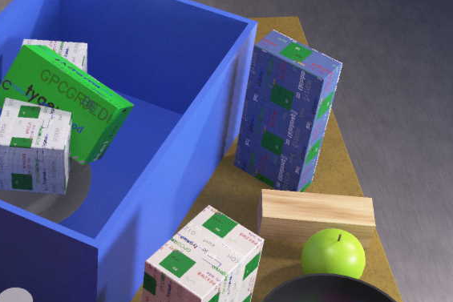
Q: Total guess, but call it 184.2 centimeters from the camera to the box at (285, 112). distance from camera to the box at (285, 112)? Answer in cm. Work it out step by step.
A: Real span ≈ 9.4 cm
Edges: (244, 102), (326, 123)
Span in pixels = √((326 − 244)² + (123 − 102)²) = 85 px
Focal length ≈ 970 px
Distance from the camera = focal length × real span / span in pixels = 970 × 9.4 / 85 = 107.3 cm
